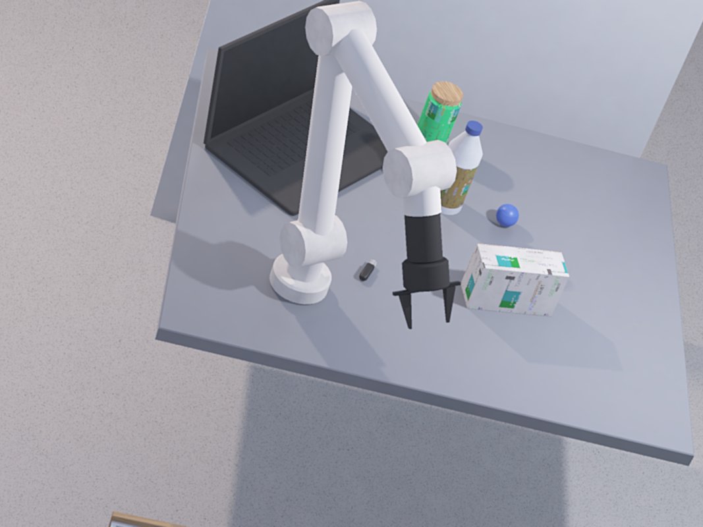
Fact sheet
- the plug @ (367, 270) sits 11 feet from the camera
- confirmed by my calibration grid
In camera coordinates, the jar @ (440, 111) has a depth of 11.7 feet.
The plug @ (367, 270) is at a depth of 11 feet.
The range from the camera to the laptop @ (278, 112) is 11.8 feet.
